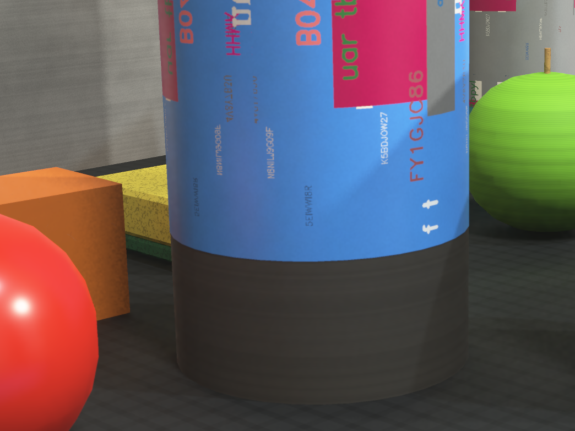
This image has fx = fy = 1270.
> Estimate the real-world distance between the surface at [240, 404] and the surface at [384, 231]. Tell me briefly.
Measured in 3D, the distance from the surface at [240, 404] to the surface at [384, 231] is 61 millimeters.
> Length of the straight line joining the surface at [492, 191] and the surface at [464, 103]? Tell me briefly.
The Euclidean distance from the surface at [492, 191] to the surface at [464, 103] measures 158 millimeters.
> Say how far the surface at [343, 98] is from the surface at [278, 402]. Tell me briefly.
Taking depth into account, the surface at [343, 98] and the surface at [278, 402] are 84 millimeters apart.
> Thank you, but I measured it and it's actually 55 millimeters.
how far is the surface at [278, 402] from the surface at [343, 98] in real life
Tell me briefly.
Measured point to point, the surface at [343, 98] and the surface at [278, 402] are 55 millimeters apart.
